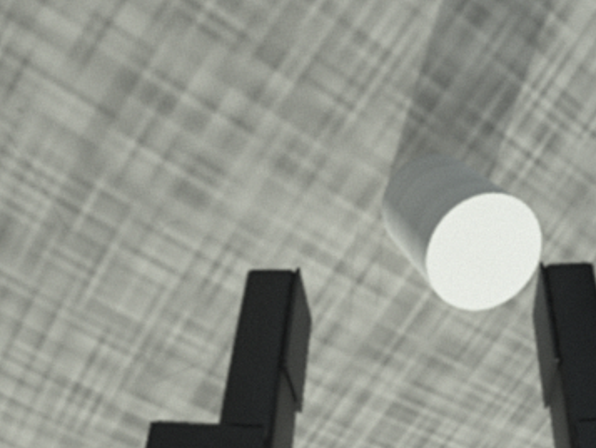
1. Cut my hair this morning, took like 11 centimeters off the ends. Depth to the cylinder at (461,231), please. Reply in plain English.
The cylinder at (461,231) sits about 16 centimeters away.
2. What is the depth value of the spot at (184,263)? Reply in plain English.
Maybe 19.2 centimeters.
